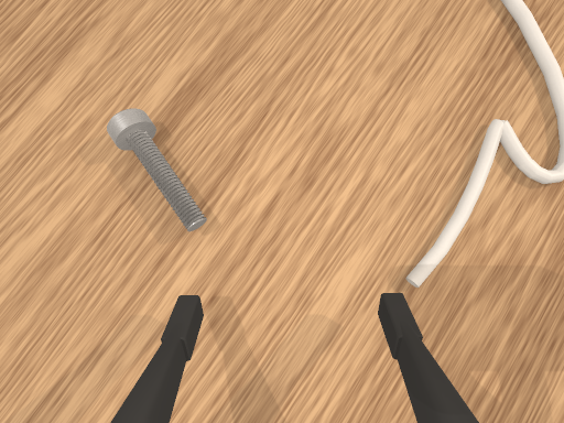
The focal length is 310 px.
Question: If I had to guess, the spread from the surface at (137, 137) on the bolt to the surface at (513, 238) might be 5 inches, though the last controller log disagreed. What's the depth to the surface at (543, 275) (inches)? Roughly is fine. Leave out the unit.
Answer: 6

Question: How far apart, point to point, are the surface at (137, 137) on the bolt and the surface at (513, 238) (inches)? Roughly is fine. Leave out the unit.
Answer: 7

